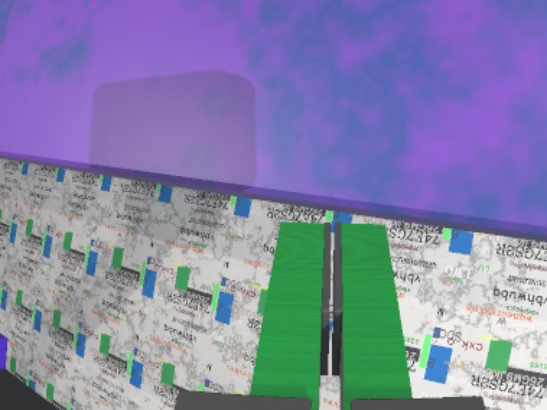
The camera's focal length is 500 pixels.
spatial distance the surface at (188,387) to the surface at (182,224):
41.4 centimetres
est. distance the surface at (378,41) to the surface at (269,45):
3.9 centimetres
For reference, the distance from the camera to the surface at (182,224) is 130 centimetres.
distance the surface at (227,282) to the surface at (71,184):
73 centimetres
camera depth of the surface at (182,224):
130 centimetres
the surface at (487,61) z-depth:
12.8 centimetres
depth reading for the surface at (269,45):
16.7 centimetres
